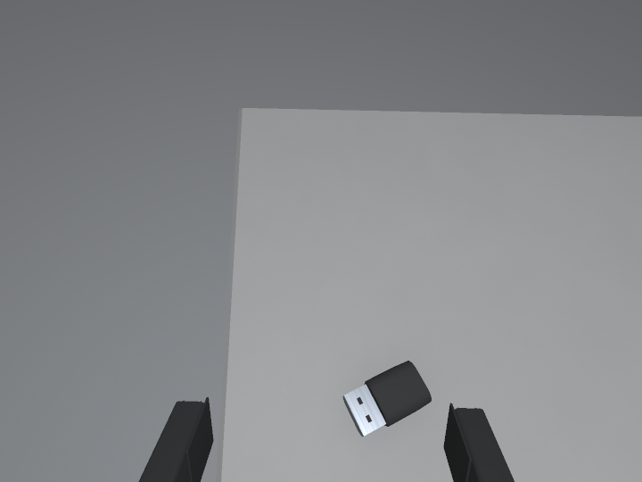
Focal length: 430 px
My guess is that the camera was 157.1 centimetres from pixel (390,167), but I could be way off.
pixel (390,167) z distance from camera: 20.3 centimetres
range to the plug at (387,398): 14.3 centimetres
